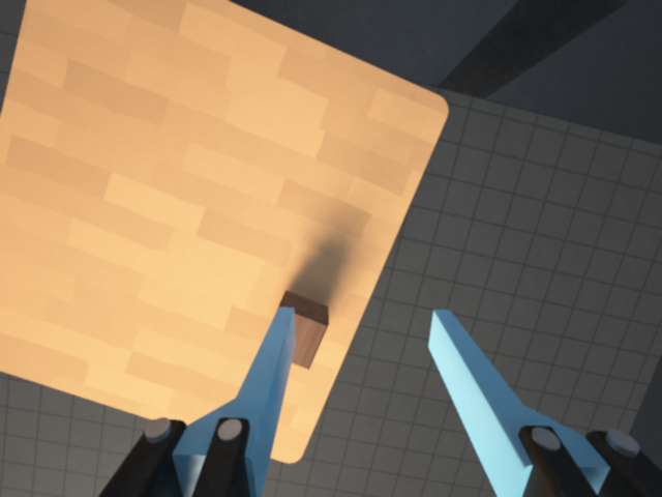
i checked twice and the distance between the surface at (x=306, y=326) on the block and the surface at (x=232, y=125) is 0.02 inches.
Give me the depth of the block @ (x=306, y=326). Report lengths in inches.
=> 6.4 inches
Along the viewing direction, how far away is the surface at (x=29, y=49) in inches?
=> 6.5 inches
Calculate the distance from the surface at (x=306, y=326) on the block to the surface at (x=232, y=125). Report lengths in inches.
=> I think there's been a mix-up: it looks like 5.1 inches, not 0.02 inches.
